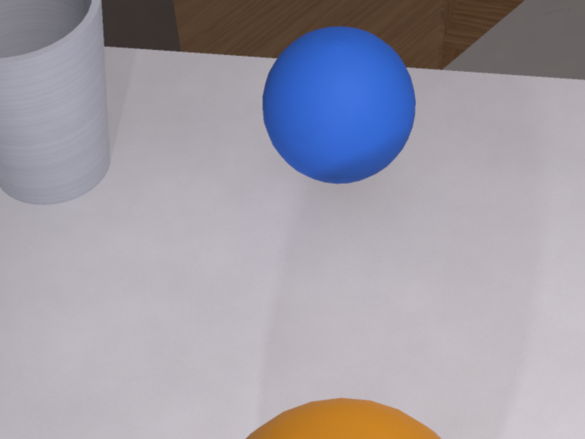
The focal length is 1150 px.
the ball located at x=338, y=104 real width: 5.6 cm
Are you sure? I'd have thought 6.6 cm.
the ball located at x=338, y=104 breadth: 5.6 cm
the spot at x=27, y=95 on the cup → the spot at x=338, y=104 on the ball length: 10.7 cm
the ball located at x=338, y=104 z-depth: 40.5 cm
